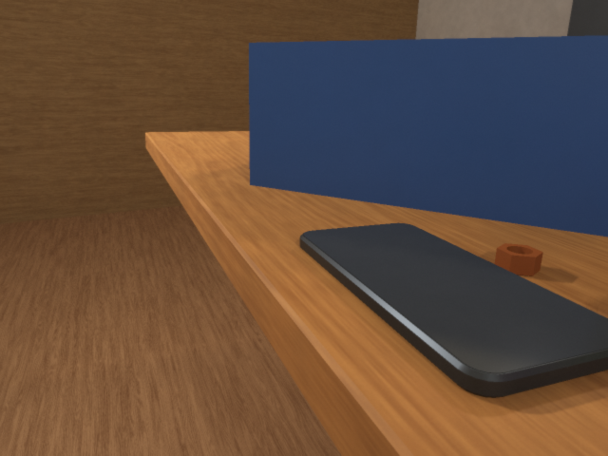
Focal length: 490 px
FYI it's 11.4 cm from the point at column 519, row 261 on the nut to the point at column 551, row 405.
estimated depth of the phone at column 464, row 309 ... 19.4 cm
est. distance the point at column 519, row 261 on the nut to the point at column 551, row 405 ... 11.4 cm
